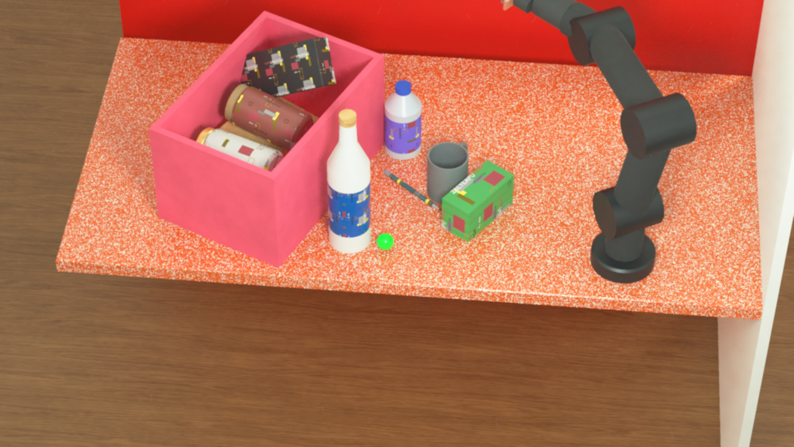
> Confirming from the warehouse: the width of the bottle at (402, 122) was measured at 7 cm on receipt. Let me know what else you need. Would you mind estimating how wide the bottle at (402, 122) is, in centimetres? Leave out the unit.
7
